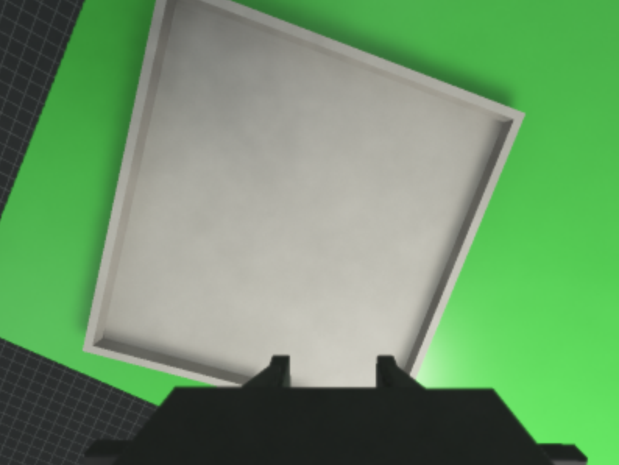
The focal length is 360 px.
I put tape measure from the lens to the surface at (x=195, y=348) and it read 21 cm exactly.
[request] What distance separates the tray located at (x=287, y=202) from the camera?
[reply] 20 cm
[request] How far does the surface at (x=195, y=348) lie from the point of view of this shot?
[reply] 21 cm
